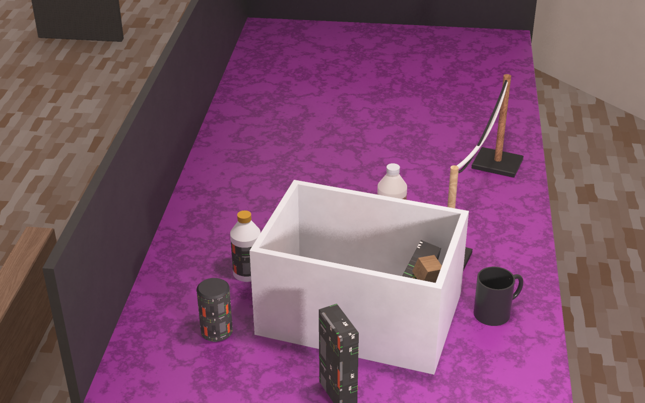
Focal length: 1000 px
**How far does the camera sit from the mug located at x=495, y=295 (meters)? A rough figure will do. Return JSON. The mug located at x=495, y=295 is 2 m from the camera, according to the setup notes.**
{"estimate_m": 2}

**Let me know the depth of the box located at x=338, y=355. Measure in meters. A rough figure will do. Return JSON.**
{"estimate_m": 1.8}

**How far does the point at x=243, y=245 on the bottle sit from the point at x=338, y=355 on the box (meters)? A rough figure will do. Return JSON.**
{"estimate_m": 0.4}

